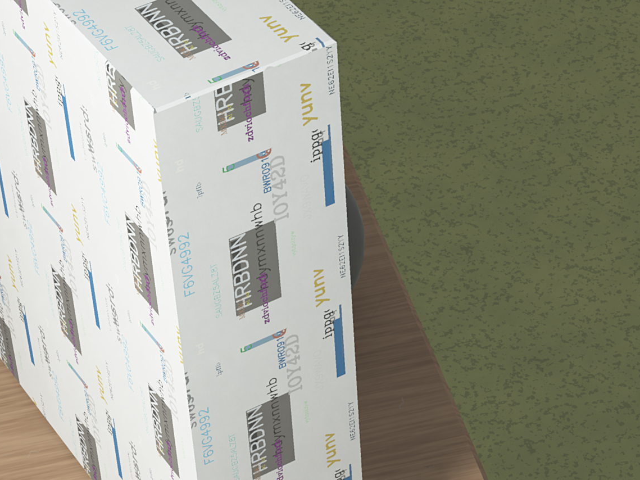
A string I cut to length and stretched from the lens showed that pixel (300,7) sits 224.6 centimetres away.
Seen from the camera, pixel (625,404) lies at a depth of 181.5 centimetres.
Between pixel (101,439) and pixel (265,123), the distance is 14.9 centimetres.
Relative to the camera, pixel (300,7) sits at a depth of 224.6 centimetres.
